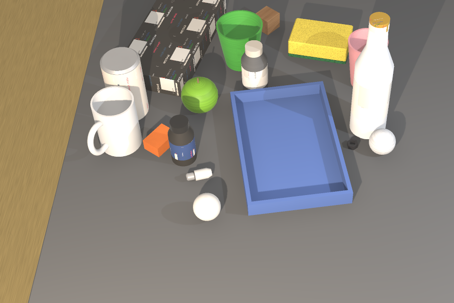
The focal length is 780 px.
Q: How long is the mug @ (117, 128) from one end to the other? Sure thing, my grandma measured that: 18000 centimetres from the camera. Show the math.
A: 18000 centimetres can't be right, so I'll go by the picture.
Depth ≈ 129.2 cm
Edges: (114, 86), (114, 155)
Apparent size = 155 - 86 = 69 px
True size = depth * apparent size / focal length = 129.2 * 69 / 780 = 11.4 cm
